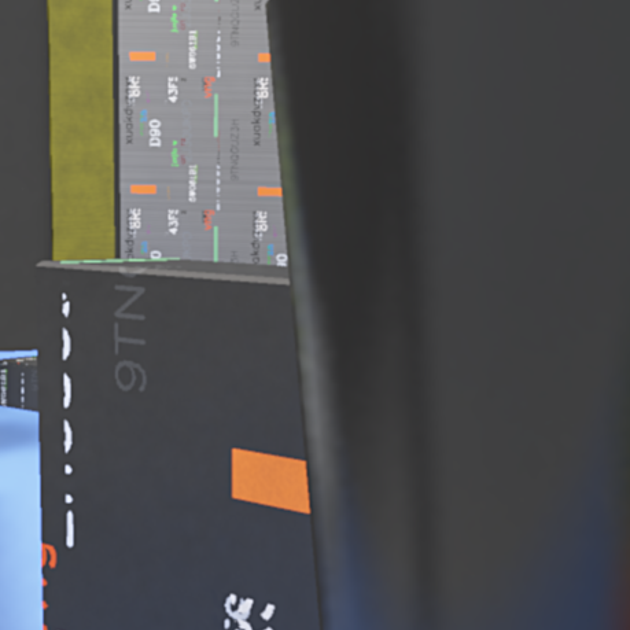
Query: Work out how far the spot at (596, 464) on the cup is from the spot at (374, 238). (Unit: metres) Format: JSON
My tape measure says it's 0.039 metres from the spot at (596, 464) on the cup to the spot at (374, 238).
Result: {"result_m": 0.039}
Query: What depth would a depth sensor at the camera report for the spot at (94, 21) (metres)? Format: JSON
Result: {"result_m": 4.572}
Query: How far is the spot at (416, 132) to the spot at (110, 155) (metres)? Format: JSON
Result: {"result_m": 4.535}
